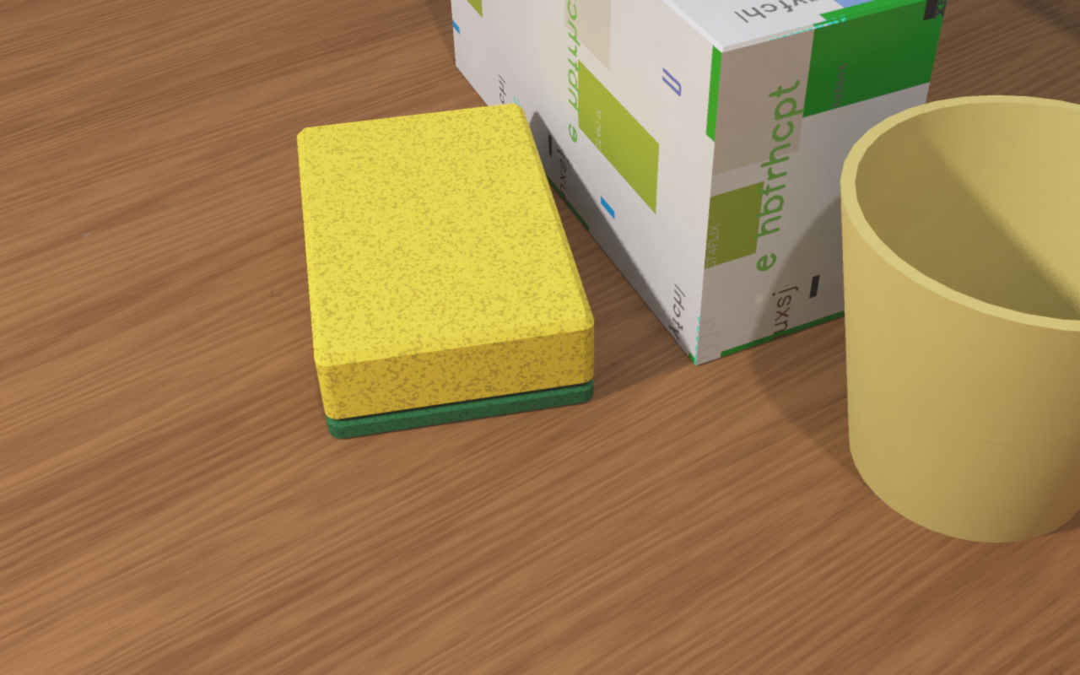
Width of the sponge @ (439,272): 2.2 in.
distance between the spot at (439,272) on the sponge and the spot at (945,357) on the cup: 4.2 in
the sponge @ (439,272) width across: 2.2 in
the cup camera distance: 8.1 in
